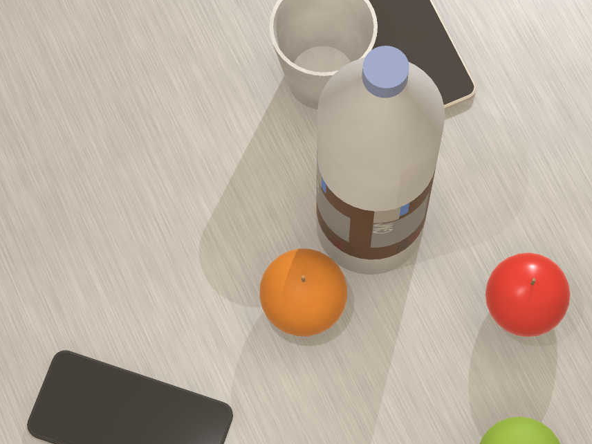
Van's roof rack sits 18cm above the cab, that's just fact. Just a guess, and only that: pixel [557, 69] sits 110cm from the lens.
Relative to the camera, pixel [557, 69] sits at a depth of 142.8cm.
